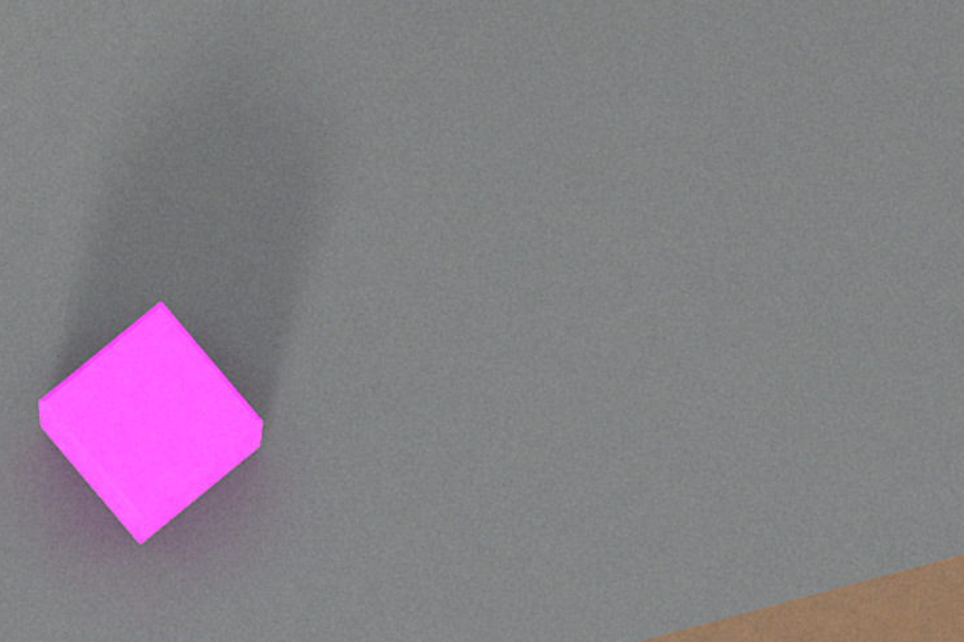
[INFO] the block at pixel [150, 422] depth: 929 millimetres
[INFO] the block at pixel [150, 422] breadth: 25 millimetres
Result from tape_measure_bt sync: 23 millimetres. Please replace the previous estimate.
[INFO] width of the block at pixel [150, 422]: 23 millimetres
